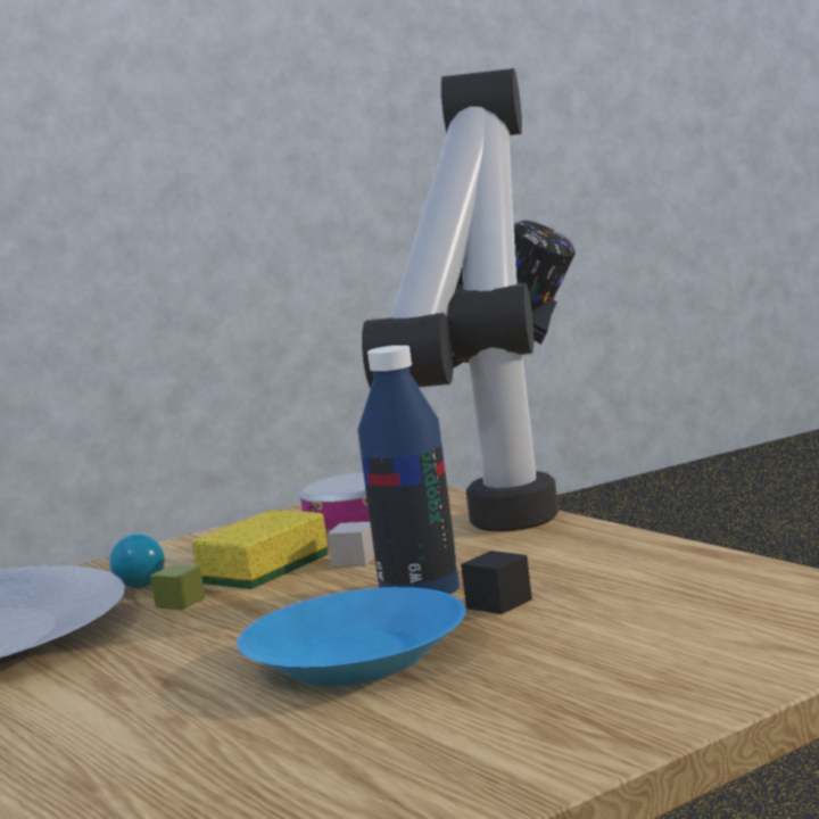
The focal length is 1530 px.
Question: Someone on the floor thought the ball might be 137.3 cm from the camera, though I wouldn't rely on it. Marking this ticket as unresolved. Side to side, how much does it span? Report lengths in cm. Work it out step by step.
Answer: Distance from the camera ≈ 122.1 cm
Edge pixels: (117, 541), (152, 573)
Apparent span = sqrt((152 - 117)^2 + (573 - 541)^2) = 47 px
Actual span = distance from the camera * apparent span / focal length = 122.1 * 47 / 1530 = 3.8 cm
